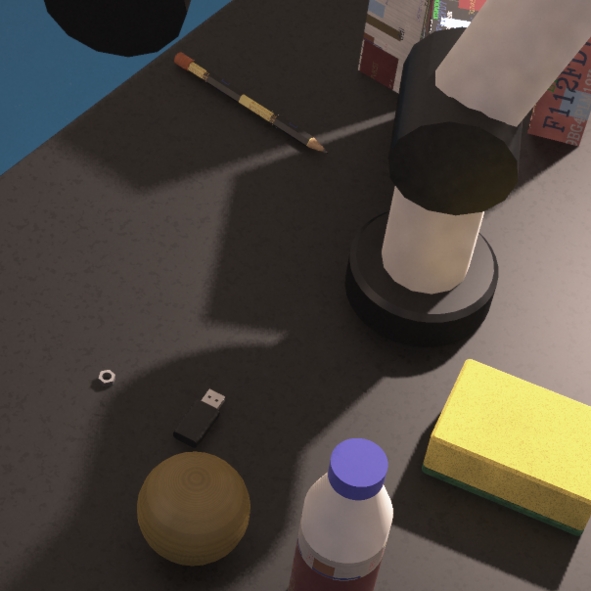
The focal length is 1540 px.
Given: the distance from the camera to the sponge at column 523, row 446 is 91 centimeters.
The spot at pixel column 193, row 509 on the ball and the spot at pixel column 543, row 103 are 43.7 centimeters apart.
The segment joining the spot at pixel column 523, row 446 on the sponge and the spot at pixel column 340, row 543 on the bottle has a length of 17.5 centimeters.
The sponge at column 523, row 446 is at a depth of 91 centimeters.
